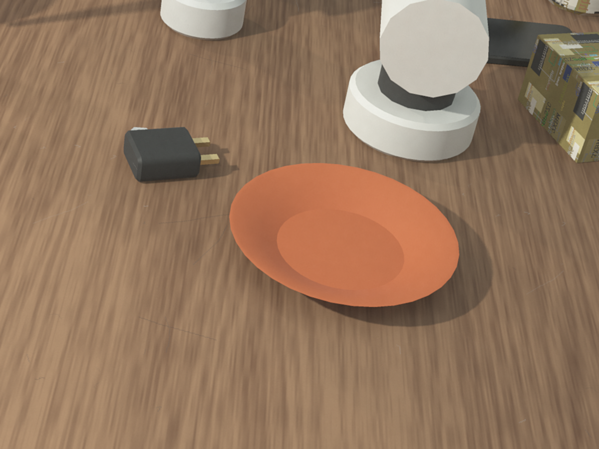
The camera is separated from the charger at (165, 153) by 87.2 centimetres.
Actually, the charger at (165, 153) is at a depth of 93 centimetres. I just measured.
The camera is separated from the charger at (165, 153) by 93 centimetres.
